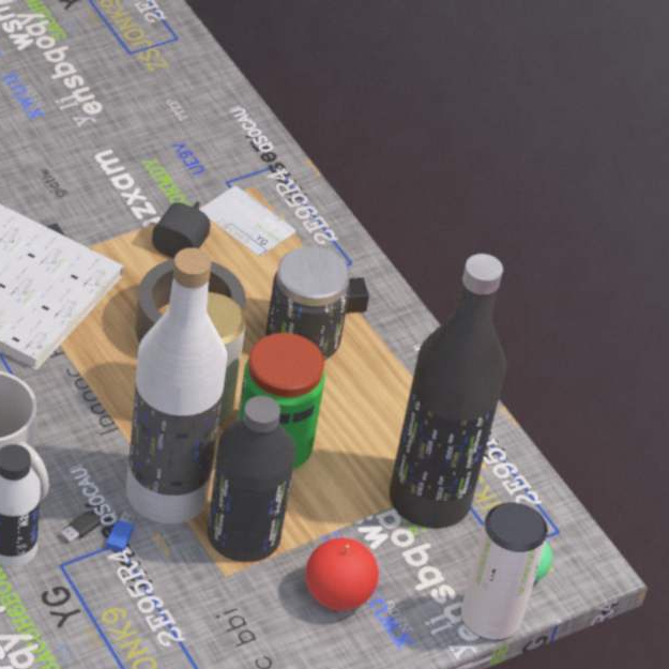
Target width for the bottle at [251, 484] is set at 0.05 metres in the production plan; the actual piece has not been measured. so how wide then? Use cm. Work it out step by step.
Distance ≈ 215.5 cm
Edge pixels: (214, 472), (289, 485)
Size in pixels = sqrt((289 - 214)^2 + (485 - 472)^2) = 76 px
Focal length ≈ 2490 px
Physical size = distance * size in pixels / focal length = 215.5 * 76 / 2490 = 6.6 cm
